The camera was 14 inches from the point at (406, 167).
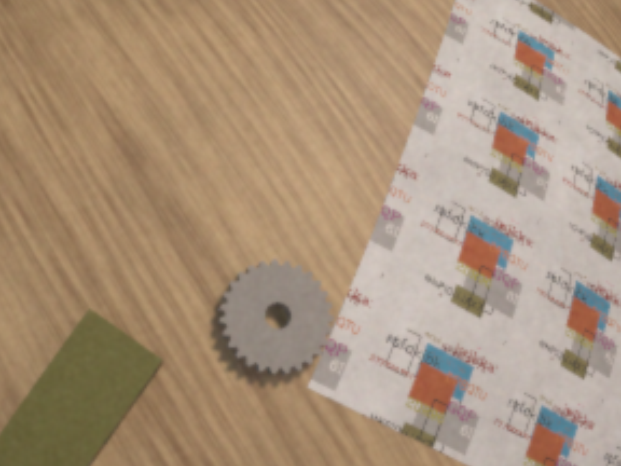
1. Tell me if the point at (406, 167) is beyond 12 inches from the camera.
Yep
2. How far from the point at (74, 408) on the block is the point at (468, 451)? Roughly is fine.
8 inches
